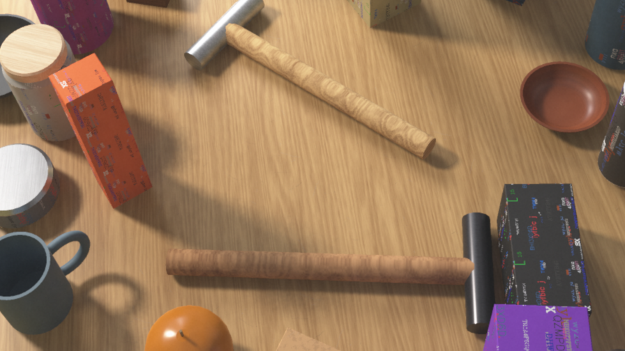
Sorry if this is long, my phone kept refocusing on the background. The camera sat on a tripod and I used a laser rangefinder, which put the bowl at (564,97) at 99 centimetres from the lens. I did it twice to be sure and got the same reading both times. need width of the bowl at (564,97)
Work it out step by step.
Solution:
Distance ≈ 99.0 cm, as given
Edge pixels: (520, 88), (608, 105)
Size in the image = √((608 − 520)² + (105 − 88)²) = 90 px
Focal length ≈ 960 px
Physical size = distance × size in the image ÷ focal length = 99.0 × 90 ÷ 960 = 9.3 cm
